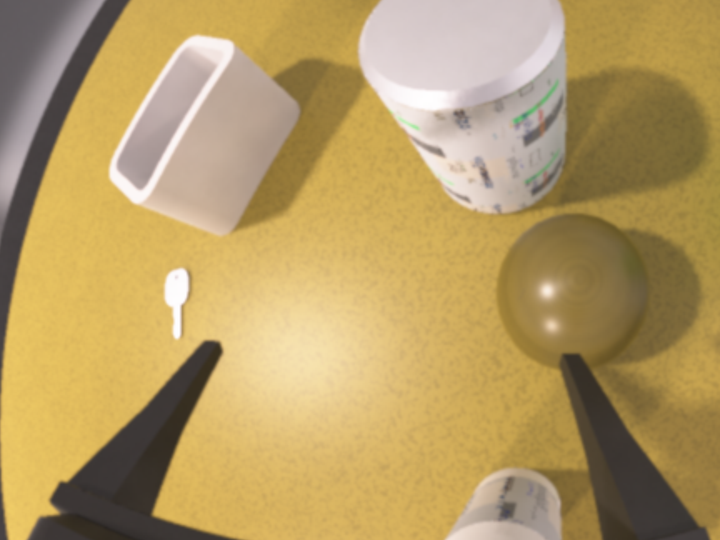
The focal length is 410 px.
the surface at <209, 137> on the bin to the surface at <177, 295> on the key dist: 12.9 centimetres.
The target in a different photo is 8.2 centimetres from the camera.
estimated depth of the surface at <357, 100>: 26.6 centimetres.
